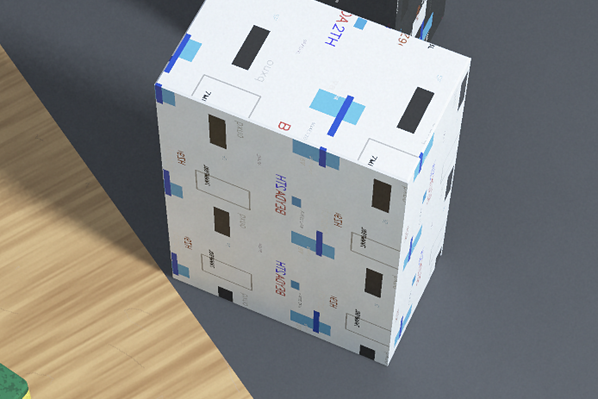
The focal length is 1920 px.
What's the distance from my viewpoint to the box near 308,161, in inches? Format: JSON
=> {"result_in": 28.1}
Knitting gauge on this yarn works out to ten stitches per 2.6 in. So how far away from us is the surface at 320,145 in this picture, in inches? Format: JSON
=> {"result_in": 27.7}
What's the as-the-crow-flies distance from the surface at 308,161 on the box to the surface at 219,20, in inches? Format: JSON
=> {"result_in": 2.6}
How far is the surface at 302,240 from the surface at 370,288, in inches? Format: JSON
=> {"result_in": 1.3}
